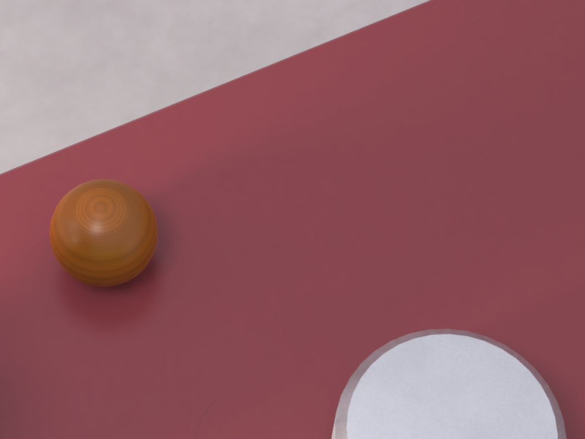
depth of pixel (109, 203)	62.4 cm
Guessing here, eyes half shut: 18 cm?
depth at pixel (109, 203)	62.4 cm
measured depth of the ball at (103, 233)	62 cm
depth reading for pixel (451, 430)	59.4 cm
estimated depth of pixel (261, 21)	157.4 cm
